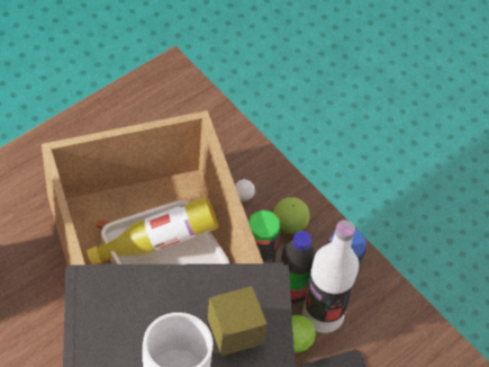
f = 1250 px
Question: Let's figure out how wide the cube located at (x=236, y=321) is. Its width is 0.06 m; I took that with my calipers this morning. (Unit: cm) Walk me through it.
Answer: Actual size ≈ 6.0 cm (from the question)
Answer: 6.0 cm
